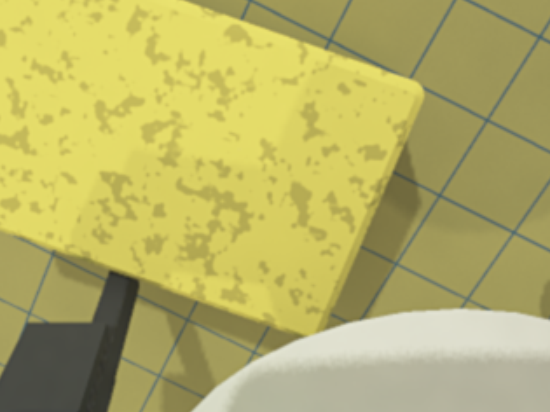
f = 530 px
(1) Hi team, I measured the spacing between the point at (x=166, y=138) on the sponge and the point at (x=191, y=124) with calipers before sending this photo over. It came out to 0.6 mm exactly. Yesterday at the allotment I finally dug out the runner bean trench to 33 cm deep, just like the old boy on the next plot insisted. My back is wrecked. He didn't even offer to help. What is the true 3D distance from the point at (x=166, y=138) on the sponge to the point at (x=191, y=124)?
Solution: That 0.6 mm doesn't fit this picture. I'd estimate 0.6 cm.
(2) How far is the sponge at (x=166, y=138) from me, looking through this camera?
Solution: roughly 10.6 cm
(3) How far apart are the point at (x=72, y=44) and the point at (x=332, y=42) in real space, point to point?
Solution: roughly 6.6 cm
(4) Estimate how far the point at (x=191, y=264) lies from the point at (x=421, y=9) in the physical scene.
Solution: roughly 8.5 cm
